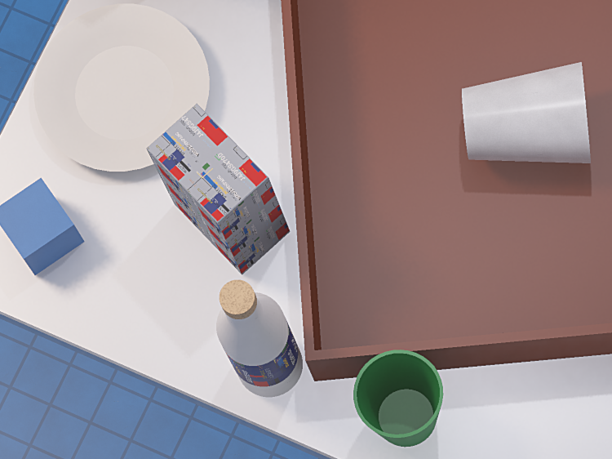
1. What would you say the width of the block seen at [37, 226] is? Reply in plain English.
The physical width of the block seen at [37, 226] comes out to 0.05 m.
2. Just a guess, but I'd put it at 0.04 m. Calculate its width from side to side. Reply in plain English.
For the block seen at [37, 226], the width is 0.05 m.
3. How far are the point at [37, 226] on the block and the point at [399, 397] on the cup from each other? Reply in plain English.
Between the point at [37, 226] on the block and the point at [399, 397] on the cup, the distance is 0.36 m.
